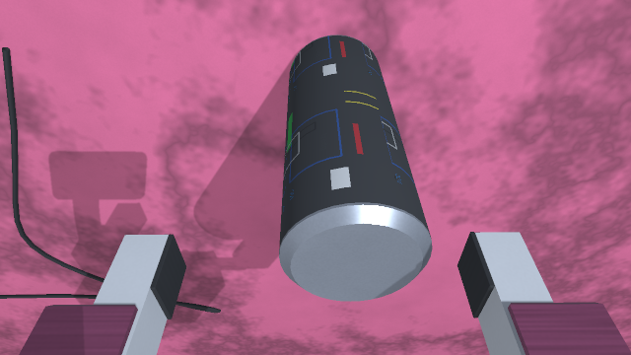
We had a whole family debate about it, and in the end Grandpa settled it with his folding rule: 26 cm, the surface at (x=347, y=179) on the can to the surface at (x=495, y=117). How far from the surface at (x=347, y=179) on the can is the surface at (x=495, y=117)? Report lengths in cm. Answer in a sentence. No need to estimate: it's 26 cm.
